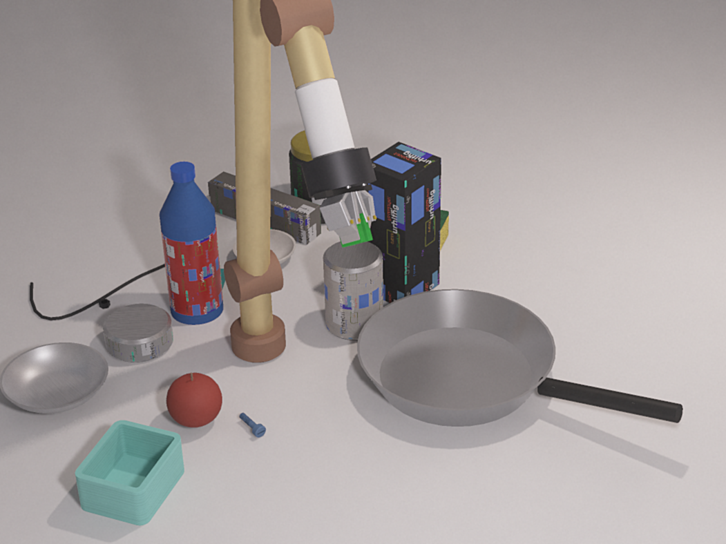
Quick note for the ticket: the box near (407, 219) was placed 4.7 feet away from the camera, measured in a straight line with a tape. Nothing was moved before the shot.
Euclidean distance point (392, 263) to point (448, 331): 0.3 feet
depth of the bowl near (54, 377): 4.6 feet
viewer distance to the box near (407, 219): 4.7 feet
